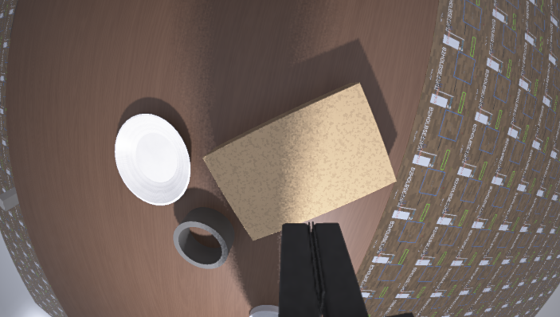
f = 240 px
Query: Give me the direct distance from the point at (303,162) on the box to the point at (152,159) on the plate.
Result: 0.253 meters.
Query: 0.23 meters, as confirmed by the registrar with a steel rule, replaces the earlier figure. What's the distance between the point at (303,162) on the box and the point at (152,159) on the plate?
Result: 0.23 meters.
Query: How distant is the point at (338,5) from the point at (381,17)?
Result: 0.058 meters.
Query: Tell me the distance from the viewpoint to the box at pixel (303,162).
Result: 0.27 meters.
